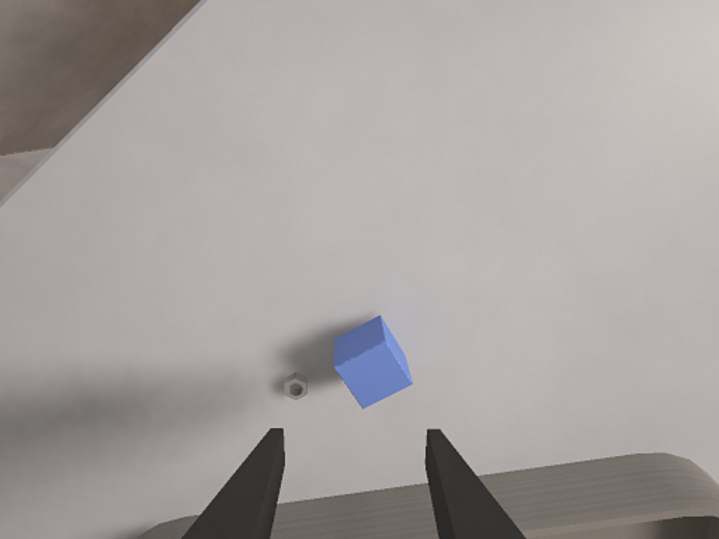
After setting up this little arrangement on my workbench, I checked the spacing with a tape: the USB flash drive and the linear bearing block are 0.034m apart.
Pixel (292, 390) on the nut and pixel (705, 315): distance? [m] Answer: 0.181m.
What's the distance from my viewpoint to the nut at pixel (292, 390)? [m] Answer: 0.195m.
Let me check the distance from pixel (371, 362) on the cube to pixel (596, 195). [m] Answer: 0.108m.
